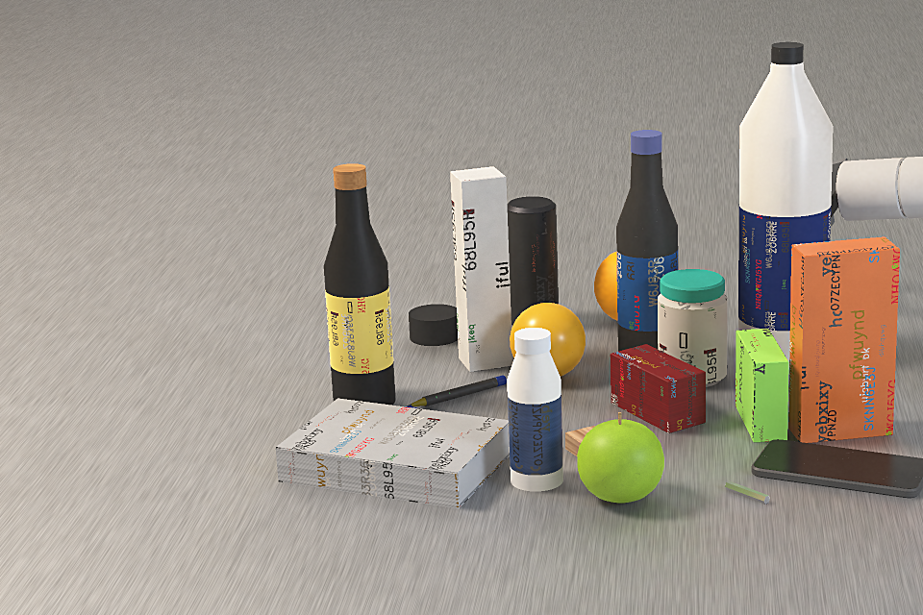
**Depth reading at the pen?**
Around 5.7 feet

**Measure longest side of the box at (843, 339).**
Around 0.6 feet

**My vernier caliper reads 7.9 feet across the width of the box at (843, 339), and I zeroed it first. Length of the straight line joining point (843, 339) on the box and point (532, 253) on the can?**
Around 1.3 feet

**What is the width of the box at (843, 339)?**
7.9 feet can't be right. It looks like about 0.3 feet.

